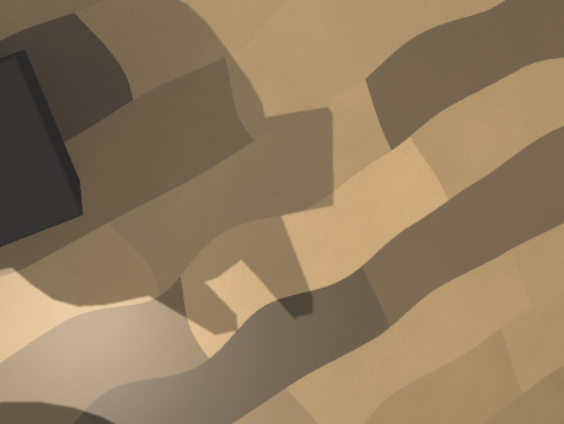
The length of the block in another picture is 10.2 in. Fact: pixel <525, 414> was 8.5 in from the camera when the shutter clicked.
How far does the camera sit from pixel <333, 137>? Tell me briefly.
Along the camera's viewing axis, pixel <333, 137> is 6.9 in out.
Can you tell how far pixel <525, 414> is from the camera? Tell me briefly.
Measured from the camera, pixel <525, 414> is 8.5 in away.
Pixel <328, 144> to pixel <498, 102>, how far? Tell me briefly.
The vector from pixel <328, 144> to pixel <498, 102> has a length of 1.9 in.
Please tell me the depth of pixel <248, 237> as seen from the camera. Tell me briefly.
Seen from the camera, pixel <248, 237> lies at a depth of 7 in.
